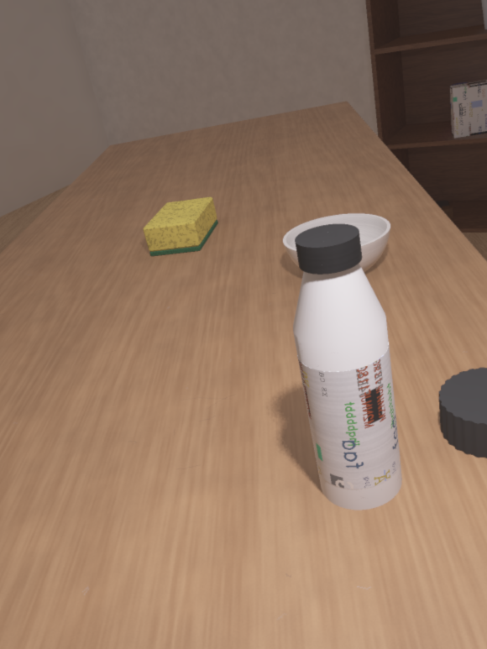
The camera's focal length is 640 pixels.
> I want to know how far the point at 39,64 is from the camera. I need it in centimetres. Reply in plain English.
Roughly 412 cm.
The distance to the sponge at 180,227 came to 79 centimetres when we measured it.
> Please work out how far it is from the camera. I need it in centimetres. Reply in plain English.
No need to estimate: it's 79 cm.
